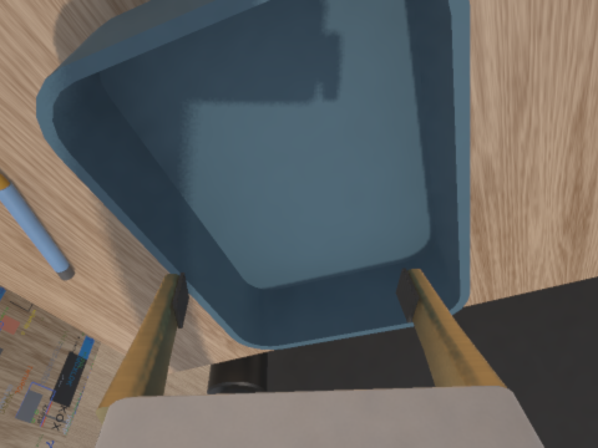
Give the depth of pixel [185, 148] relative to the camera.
25.8 cm
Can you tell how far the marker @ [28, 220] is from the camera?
29 cm
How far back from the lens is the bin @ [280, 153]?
26.5 cm
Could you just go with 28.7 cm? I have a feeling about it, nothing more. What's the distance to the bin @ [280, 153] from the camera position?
26.5 cm
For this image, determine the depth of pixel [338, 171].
27.8 cm
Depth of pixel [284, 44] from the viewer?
21.1 cm
